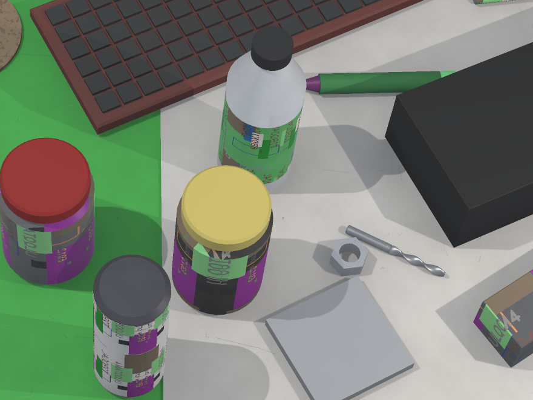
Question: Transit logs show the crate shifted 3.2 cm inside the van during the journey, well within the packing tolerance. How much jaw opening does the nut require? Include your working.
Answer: Depth ≈ 125.4 cm
Edge pixels: (332, 250), (363, 262)
Size in pixels = √((363 - 332)² + (262 - 250)²) = 33 px
Focal length ≈ 1630 px
Actual size = depth · size in pixels / focal length = 125.4 · 33 / 1630 = 2.5 cm
